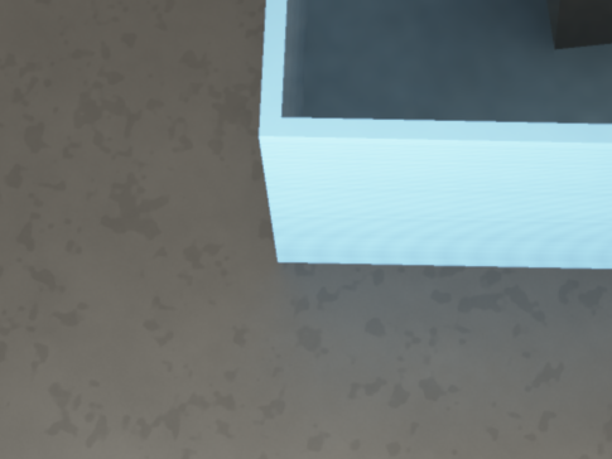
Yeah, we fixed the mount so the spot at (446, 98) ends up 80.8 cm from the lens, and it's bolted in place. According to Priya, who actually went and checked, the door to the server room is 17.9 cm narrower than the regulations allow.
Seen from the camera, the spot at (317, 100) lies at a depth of 81 cm.
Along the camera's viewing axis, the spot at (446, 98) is 80.8 cm out.
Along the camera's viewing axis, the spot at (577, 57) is 81.2 cm out.
